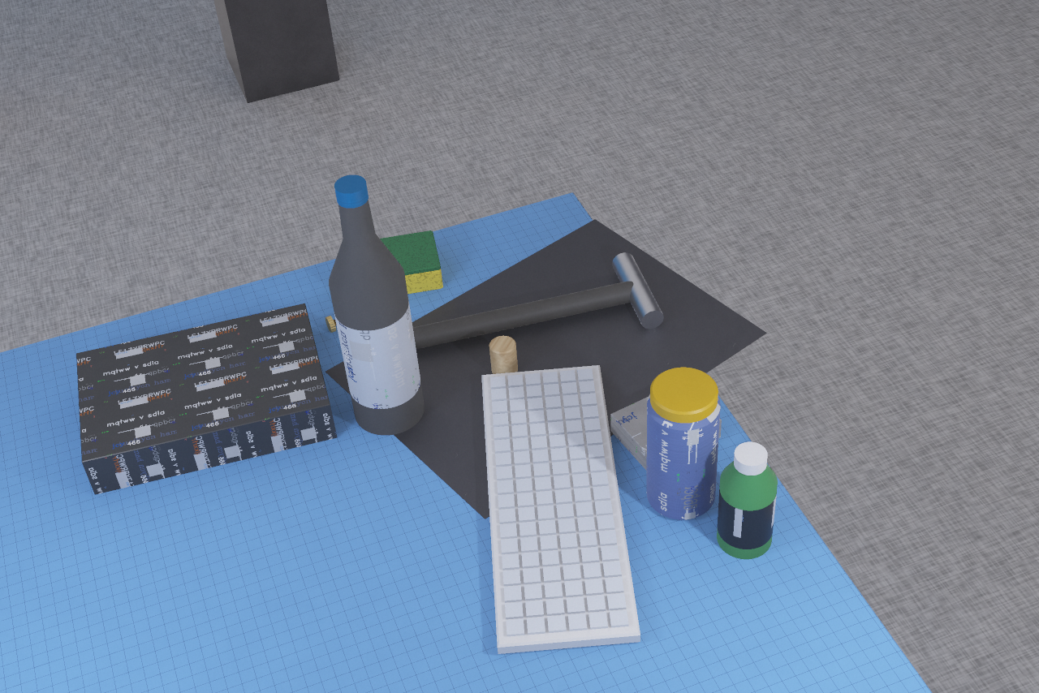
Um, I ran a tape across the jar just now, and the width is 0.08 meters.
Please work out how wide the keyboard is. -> 0.16 meters
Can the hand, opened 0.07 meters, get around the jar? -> no
